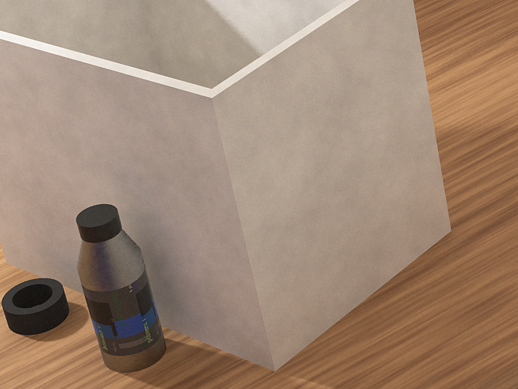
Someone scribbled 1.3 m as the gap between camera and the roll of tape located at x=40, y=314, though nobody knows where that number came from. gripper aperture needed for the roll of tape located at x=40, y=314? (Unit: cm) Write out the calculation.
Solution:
Distance from the camera ≈ 144.5 cm
Endpoints: (5, 315), (65, 297)
Size in pixels = sqrt((65 - 5)^2 + (315 - 297)^2) = 63 px
Focal length ≈ 1910 px
Real size = distance from the camera * size in pixels / focal length = 144.5 * 63 / 1910 = 4.8 cm
